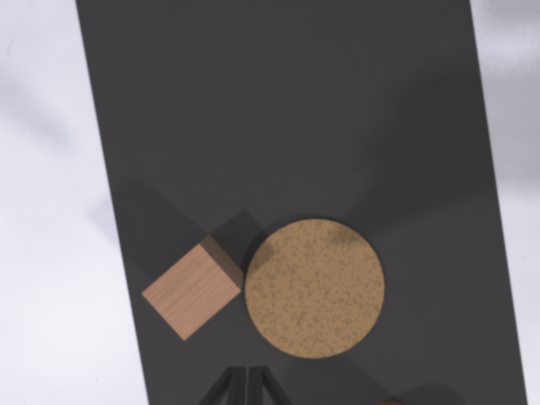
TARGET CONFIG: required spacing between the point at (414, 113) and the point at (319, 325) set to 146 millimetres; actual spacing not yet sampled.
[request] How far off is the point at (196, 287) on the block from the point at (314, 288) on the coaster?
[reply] approximately 77 millimetres
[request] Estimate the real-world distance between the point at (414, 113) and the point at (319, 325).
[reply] approximately 144 millimetres
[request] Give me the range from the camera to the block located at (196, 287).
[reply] approximately 184 millimetres
